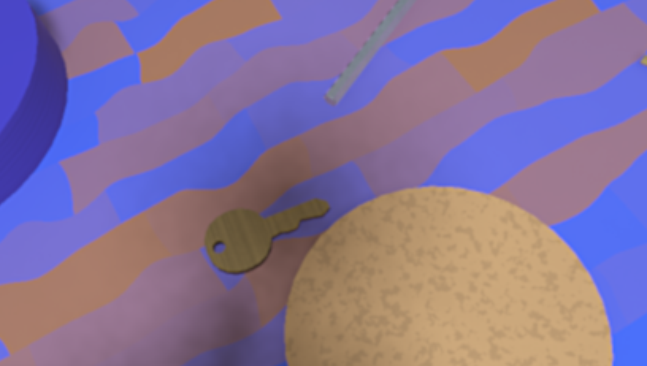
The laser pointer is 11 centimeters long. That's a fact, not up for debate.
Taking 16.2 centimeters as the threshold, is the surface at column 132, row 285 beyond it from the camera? yes
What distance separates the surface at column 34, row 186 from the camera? The depth is 21 centimeters.
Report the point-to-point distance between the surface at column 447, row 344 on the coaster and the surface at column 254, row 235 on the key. That's roughly 6.6 centimeters.
